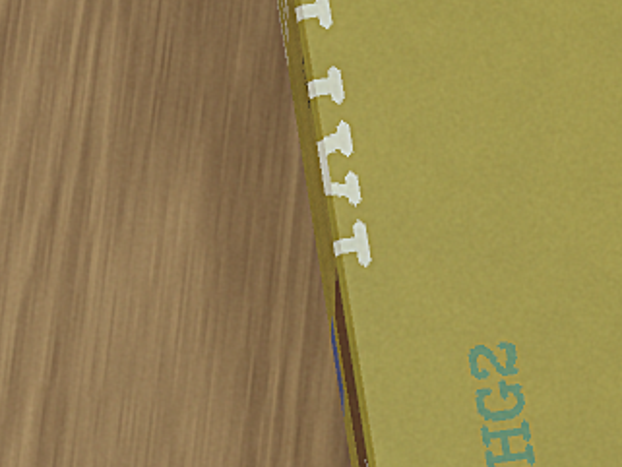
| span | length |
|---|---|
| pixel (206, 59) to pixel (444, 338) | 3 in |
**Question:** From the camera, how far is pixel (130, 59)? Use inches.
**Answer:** Roughly 27 in

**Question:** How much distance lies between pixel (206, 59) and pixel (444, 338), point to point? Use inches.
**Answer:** 3 in

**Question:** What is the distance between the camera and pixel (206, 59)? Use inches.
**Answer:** Roughly 27 in

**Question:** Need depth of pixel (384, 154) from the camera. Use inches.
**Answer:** Roughly 25 in

